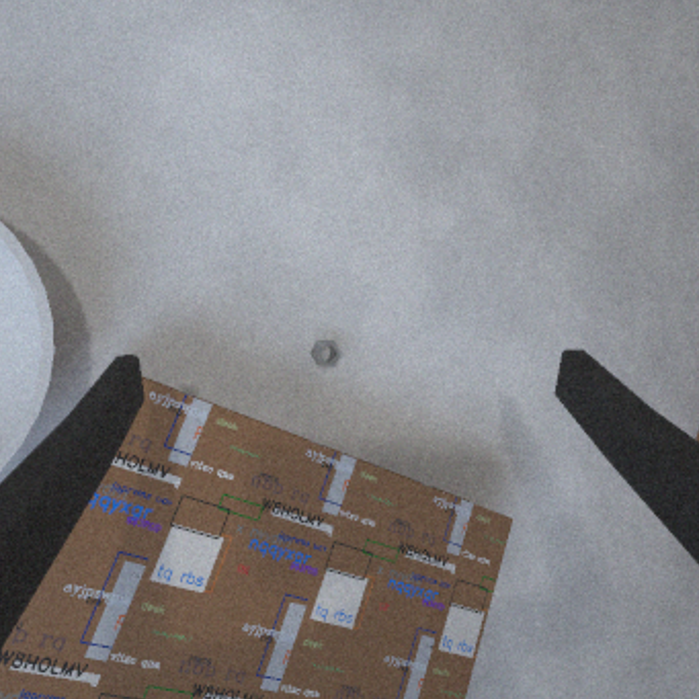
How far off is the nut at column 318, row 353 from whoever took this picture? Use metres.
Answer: The distance between the lens and the nut at column 318, row 353 is 0.207 meters.
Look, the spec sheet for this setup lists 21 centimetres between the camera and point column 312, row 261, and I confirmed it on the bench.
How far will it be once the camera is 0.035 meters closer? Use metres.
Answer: It works out to 0.175 meters.
